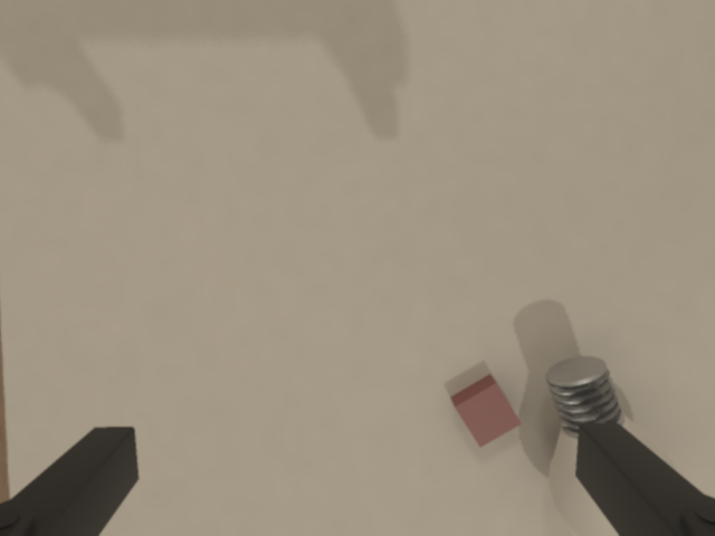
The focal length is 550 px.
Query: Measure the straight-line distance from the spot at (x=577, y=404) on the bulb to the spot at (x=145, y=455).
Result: 202 millimeters
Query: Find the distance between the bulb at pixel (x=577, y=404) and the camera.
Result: 226 millimeters
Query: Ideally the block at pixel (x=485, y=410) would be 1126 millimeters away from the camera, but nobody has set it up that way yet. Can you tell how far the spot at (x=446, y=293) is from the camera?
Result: 256 millimeters
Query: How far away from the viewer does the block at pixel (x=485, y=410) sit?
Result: 252 millimeters
